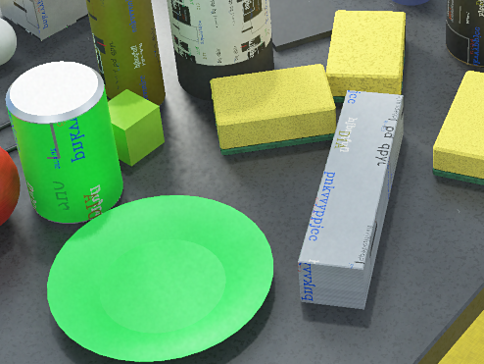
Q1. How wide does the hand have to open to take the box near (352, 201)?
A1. 5.2 cm wide.

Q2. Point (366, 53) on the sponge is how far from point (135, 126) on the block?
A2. approx 21.4 cm

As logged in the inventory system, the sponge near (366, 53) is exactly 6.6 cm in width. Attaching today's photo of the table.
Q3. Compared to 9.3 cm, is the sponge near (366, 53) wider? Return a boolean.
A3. false

